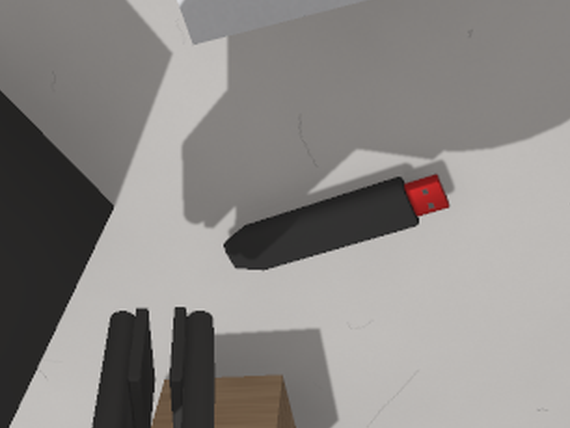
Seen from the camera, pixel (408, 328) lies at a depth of 0.184 m.
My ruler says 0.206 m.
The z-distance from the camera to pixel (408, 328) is 0.206 m.
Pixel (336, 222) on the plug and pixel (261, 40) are 0.047 m apart.
